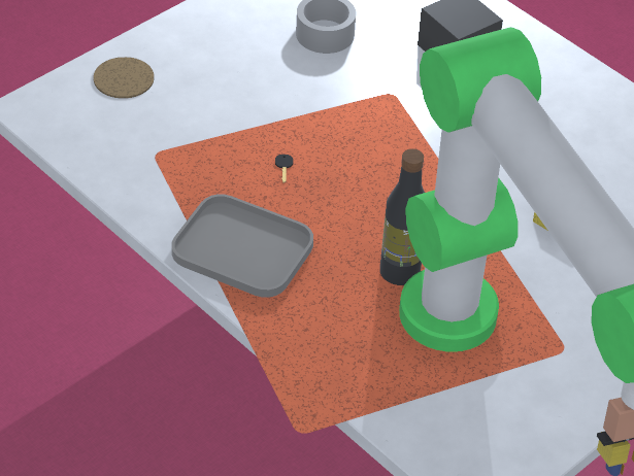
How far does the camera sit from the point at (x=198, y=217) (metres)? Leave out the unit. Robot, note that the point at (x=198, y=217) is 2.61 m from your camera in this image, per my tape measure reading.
2.61

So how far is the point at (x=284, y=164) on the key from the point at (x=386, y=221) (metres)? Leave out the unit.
0.29

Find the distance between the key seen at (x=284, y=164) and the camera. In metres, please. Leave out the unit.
2.7

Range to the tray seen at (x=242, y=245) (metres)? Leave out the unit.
2.57

